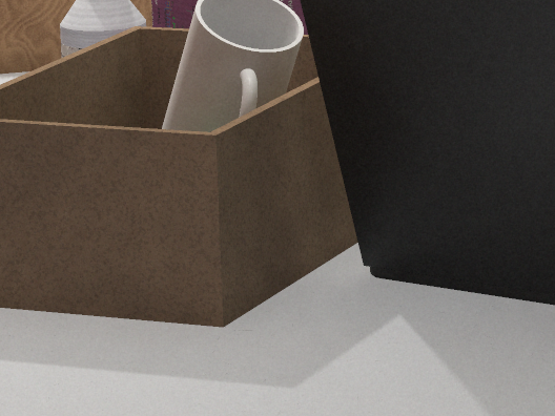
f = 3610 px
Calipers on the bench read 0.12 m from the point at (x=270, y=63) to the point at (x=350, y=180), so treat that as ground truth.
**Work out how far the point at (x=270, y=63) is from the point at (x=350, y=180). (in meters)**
0.12 m

